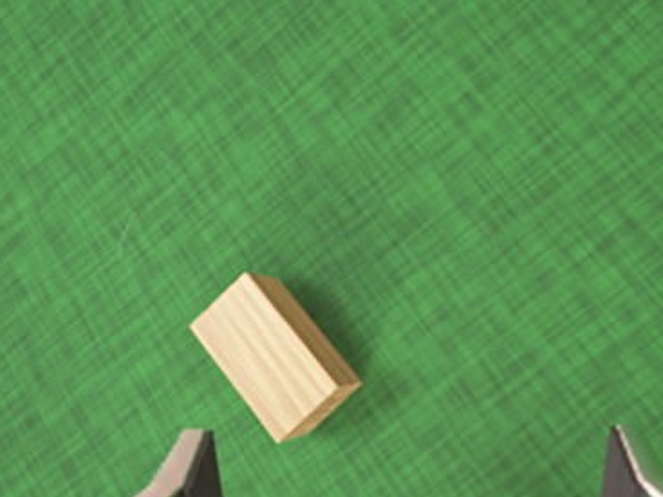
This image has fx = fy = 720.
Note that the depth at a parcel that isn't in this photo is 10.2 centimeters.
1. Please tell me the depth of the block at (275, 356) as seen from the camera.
21.5 centimeters.
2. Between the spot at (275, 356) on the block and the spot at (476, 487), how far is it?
7.1 centimeters.
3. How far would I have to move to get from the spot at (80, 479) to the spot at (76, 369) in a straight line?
3.7 centimeters.
